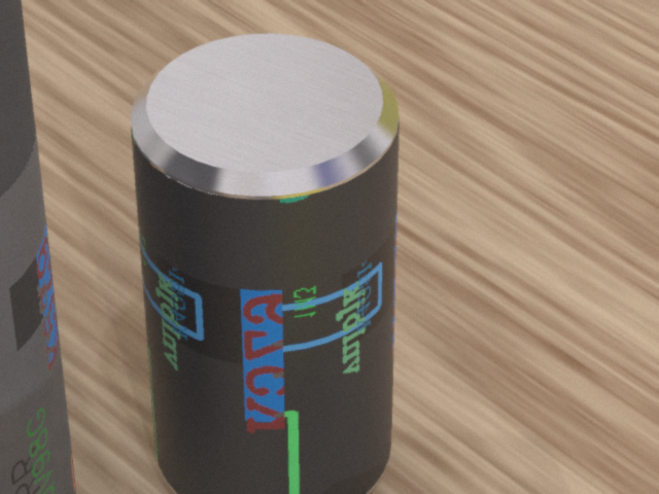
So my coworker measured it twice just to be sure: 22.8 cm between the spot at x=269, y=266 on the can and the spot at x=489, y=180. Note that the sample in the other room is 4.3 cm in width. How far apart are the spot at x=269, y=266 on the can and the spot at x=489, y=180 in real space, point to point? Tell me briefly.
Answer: It comes to 22.8 cm.
